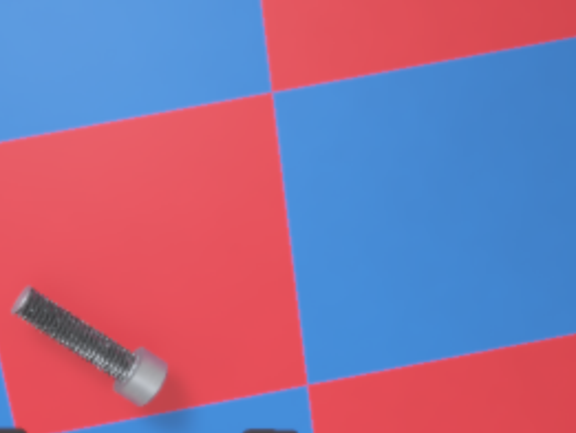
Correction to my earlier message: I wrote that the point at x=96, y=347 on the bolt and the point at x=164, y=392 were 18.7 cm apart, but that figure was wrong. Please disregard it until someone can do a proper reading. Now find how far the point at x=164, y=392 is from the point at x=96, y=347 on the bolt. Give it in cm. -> Approx. 1.9 centimetres.
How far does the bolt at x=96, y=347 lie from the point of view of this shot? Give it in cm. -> Approx. 17.7 centimetres.
